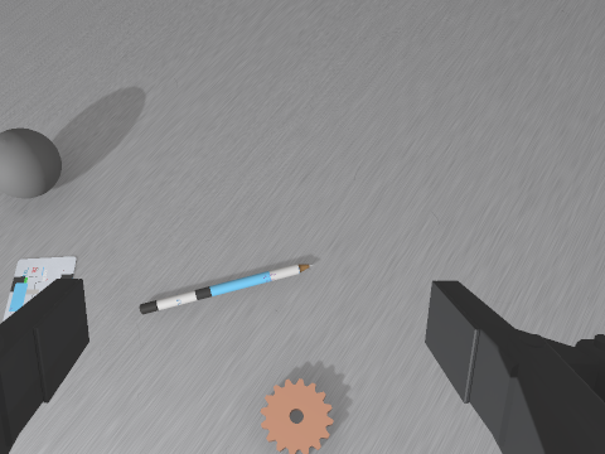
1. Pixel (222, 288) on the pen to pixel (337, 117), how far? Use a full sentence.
Between pixel (222, 288) on the pen and pixel (337, 117), the distance is 20.9 cm.
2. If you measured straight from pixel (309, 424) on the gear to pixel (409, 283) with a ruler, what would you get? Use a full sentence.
A straight line from pixel (309, 424) on the gear to pixel (409, 283) would be 13.7 cm long.
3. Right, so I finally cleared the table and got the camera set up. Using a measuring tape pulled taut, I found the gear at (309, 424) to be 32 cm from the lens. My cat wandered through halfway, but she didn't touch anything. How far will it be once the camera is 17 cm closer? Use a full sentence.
It works out to 15 cm.
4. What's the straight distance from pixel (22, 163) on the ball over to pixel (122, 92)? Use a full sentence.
The 3D distance between pixel (22, 163) on the ball and pixel (122, 92) comes to 14.5 cm.
